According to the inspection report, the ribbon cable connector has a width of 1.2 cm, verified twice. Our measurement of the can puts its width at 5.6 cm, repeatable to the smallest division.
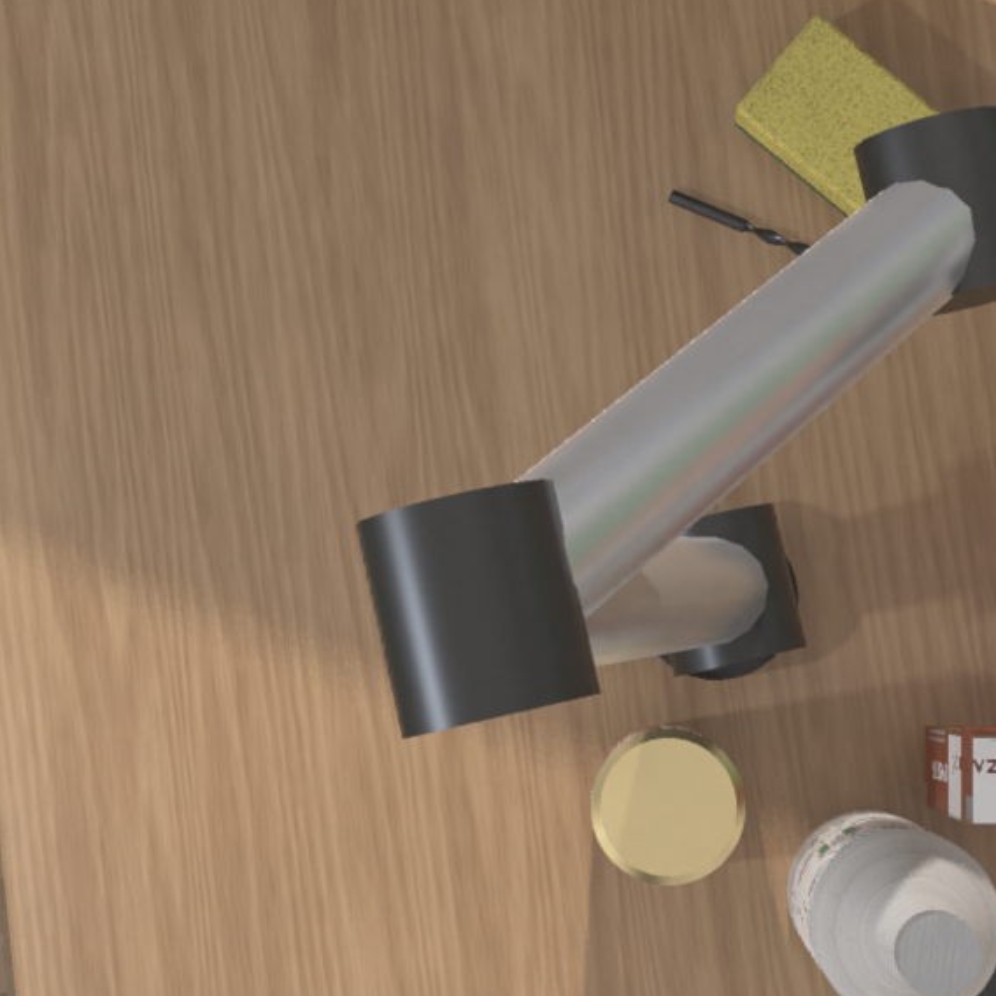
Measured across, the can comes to 5.6 cm.
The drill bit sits 111.5 cm from the camera.
